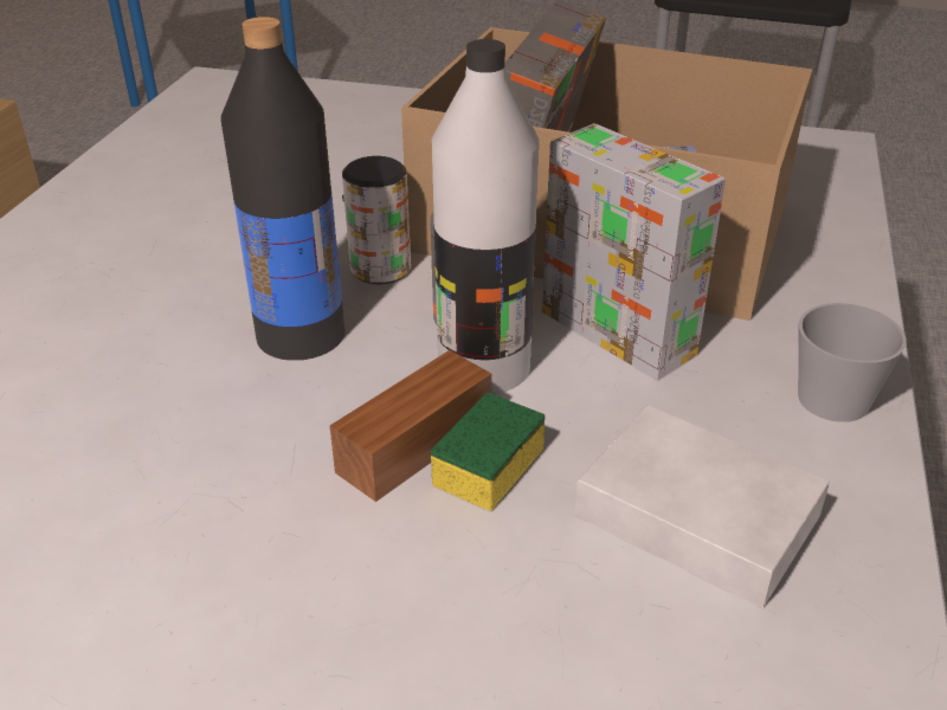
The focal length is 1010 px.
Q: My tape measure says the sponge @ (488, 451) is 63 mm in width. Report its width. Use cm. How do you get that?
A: Actual span = 6.3 cm (as stated)
There's nothing to calculate: the width is 6.3 cm.
